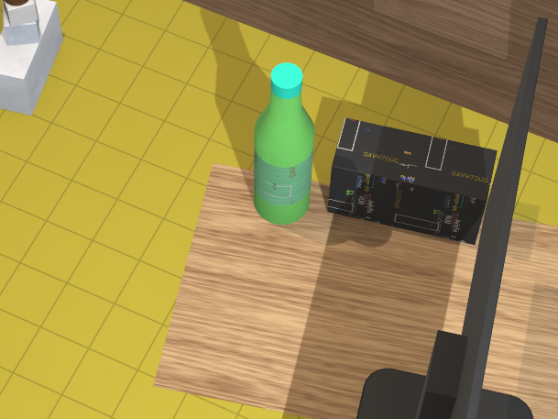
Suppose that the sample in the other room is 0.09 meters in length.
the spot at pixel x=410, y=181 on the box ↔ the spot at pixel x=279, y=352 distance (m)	0.22
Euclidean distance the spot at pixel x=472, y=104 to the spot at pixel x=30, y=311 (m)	1.22
